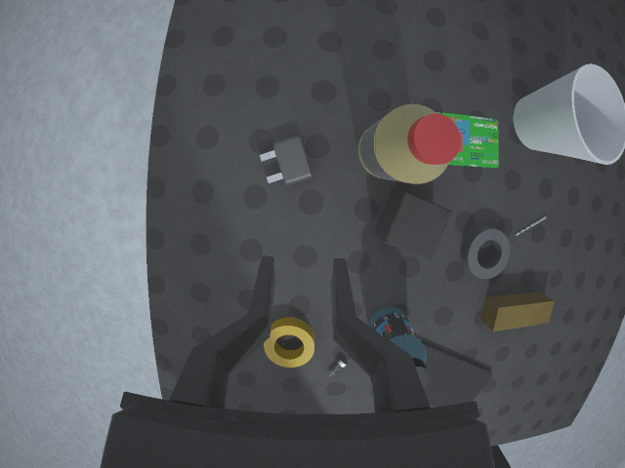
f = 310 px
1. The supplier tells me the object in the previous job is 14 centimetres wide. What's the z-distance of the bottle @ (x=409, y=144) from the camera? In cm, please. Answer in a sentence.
The camera is 17.5 centimetres from the bottle @ (x=409, y=144).
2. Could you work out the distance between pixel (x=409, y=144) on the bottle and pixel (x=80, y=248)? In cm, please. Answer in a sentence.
I'd say 163.6 centimetres.
